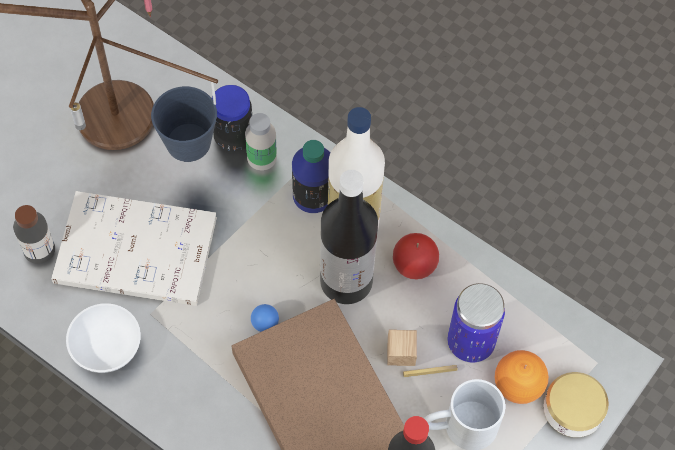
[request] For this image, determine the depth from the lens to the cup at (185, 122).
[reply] Roughly 2.06 m from the viewpoint.
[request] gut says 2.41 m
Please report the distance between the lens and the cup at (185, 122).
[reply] The cup at (185, 122) sits about 2.06 m away.
